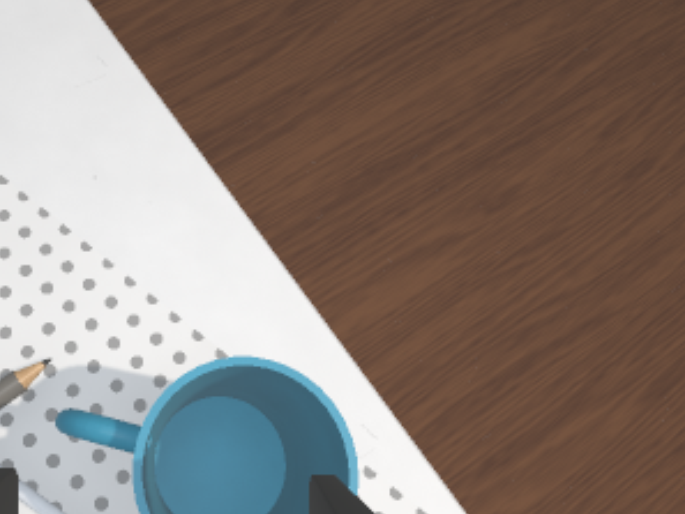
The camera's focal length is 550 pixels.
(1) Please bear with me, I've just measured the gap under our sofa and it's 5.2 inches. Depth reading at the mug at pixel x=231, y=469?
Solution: about 10.5 inches
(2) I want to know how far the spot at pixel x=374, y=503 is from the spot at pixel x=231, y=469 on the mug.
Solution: about 2.9 inches
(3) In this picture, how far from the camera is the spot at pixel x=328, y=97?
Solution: about 54.5 inches
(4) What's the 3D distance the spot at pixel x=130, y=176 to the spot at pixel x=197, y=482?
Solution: about 6.9 inches
